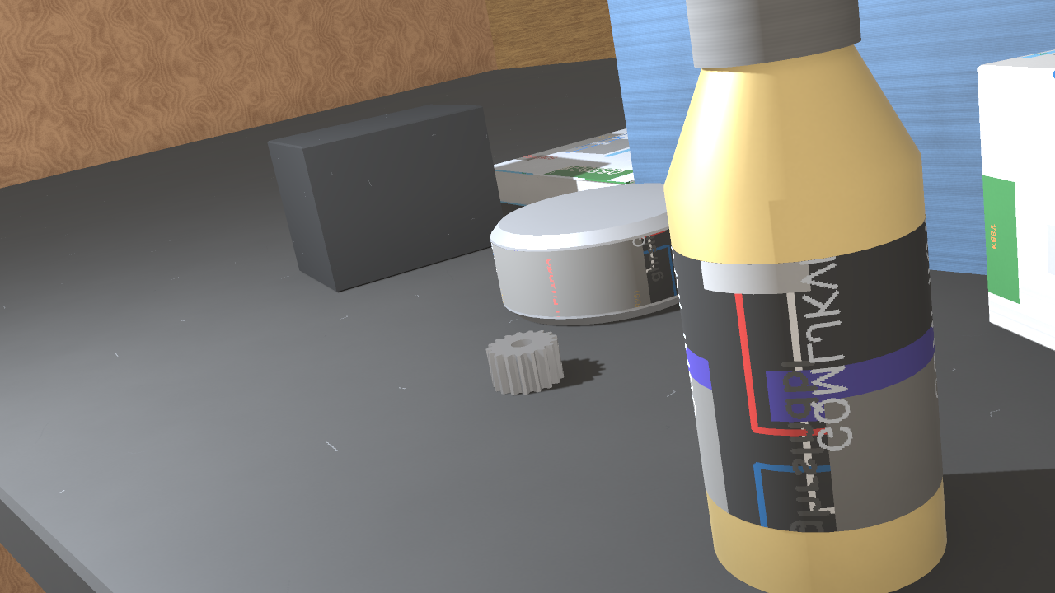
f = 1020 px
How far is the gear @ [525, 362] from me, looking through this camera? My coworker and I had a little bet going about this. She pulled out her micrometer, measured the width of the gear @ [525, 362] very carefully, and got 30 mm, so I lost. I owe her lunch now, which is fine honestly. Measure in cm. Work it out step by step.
Actual size = 3.0 cm (from the question)
Opposite edges: (490, 369), (560, 355)
Apparent size = sqrt((560 - 490)**2 + (369 - 355)**2) = 71 px
Distance from the camera = focal length * actual size / apparent size = 1020 * 3.0 / 71 = 43.1 cm
